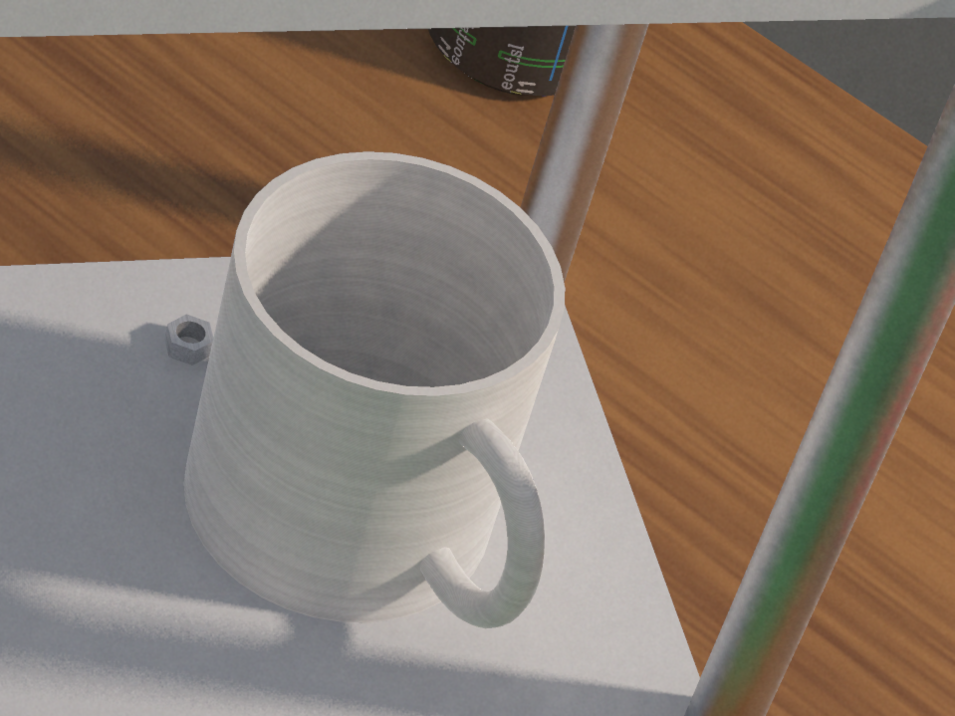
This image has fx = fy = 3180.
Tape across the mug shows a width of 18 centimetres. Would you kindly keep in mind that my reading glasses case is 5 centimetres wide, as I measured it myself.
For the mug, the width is 18 centimetres.
